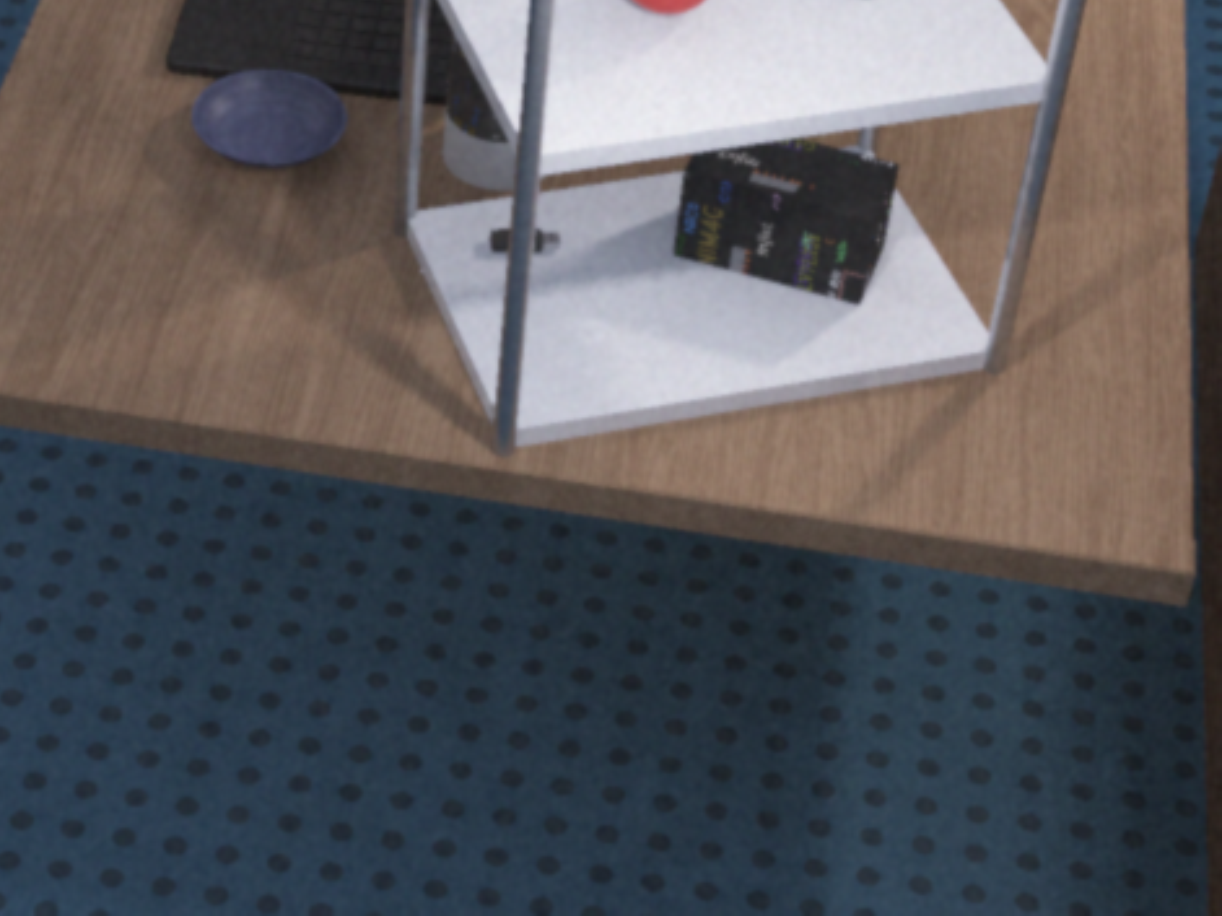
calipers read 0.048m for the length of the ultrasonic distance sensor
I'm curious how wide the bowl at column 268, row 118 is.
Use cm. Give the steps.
Distance from the camera ≈ 222.3 cm
Endpoints: (193, 119), (346, 119)
Span in the image = 346 − 193 = 153 px
Focal length ≈ 3270 px
Physical span = distance from the camera × span in the image / focal length = 222.3 × 153 / 3270 = 10.4 cm
